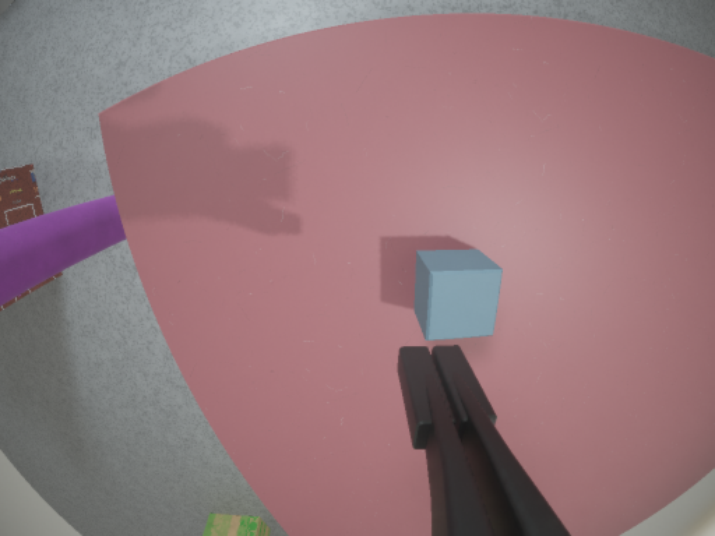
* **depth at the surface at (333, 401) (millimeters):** 232
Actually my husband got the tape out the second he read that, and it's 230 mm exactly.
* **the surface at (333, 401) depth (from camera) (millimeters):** 230
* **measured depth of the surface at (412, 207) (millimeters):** 185
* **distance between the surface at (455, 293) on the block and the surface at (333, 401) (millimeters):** 129
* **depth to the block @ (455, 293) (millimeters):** 160
